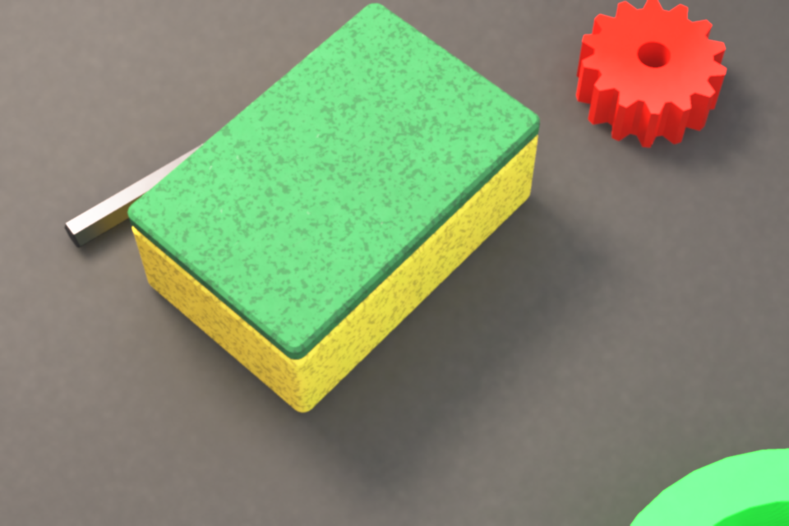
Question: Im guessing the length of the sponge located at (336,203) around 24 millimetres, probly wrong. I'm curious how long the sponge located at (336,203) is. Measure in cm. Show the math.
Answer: Depth ≈ 38.7 cm
Opposite edges: (200, 327), (467, 66)
Apparent size = √((467 - 200)² + (327 - 66)²) = 373 px
Focal length ≈ 1480 px
Real size = depth · apparent size / focal length = 38.7 · 373 / 1480 = 9.8 cm
